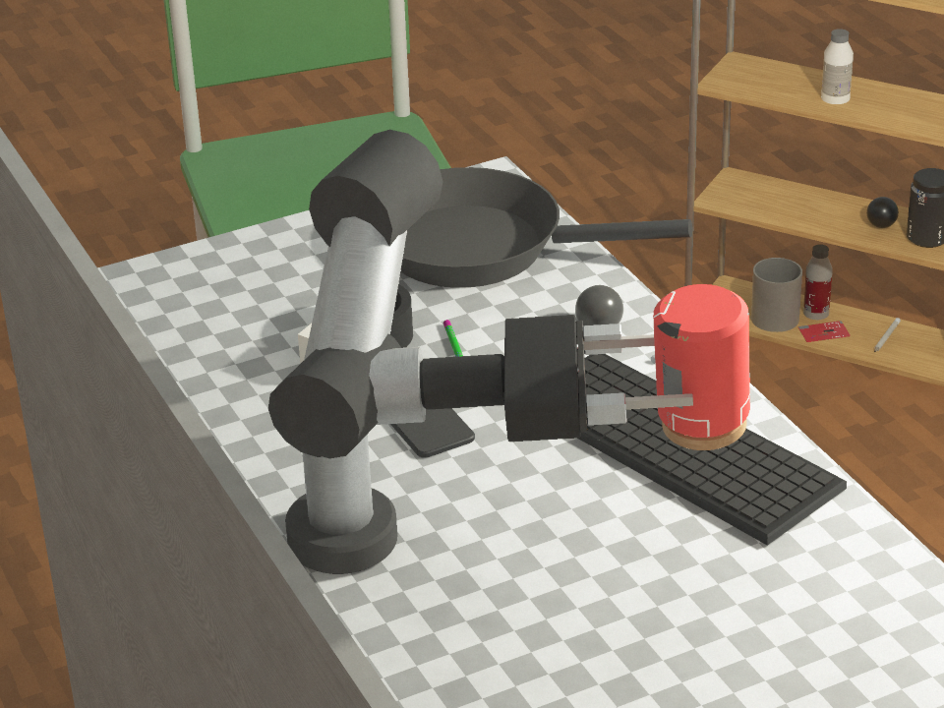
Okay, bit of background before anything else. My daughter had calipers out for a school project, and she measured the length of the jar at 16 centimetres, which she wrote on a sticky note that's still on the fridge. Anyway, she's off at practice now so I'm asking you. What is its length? 16 centimetres
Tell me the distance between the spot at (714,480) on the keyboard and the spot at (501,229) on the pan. about 64 centimetres
